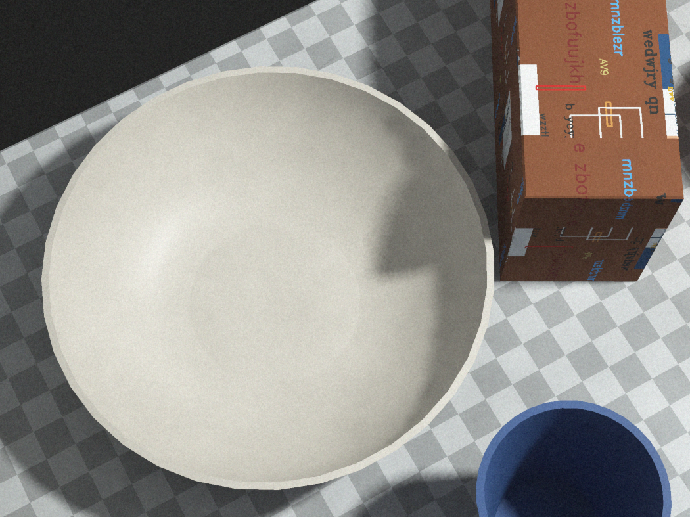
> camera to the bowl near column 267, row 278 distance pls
I'd estimate 59.7 cm.
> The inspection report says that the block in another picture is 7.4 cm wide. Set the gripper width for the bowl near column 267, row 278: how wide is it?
I'd estimate 18.6 cm.
